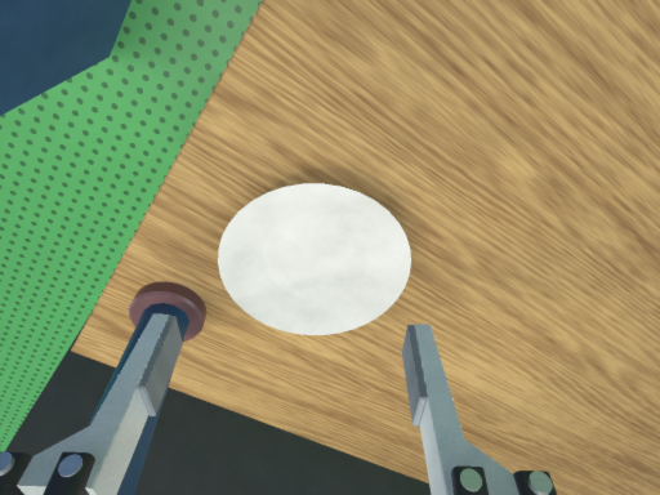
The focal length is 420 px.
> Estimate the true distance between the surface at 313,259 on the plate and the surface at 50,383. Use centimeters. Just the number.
54.3
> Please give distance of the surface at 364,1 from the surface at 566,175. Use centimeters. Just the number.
26.6
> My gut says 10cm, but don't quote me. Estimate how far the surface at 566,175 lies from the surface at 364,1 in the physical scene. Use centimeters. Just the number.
26.6
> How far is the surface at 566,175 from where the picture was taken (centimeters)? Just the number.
43.3
